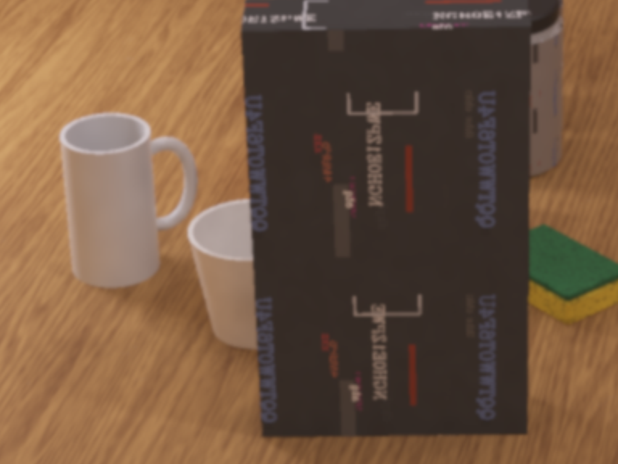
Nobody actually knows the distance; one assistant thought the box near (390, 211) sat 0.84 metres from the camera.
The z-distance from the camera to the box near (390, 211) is 1.63 metres.
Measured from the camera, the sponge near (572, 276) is 1.84 metres away.
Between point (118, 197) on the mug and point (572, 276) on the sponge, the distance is 0.34 metres.
